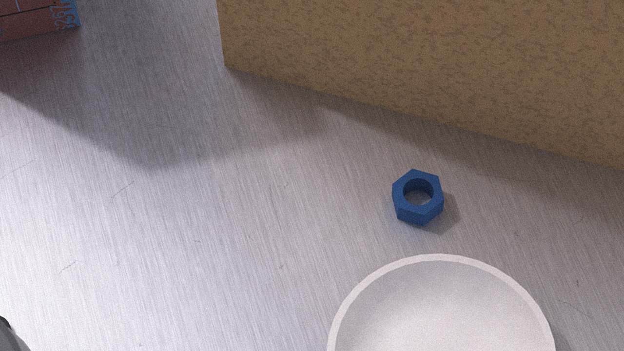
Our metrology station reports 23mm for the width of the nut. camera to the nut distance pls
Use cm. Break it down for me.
Actual span = 2.3 cm (given)
Edges: (392, 190), (443, 204)
Span in the image = √((443 − 392)² + (204 − 190)²) = 53 px
Focal length ≈ 1450 px
Distance from the camera = focal length × actual span ÷ span in the image = 1450 × 2.3 ÷ 53 = 62.9 cm
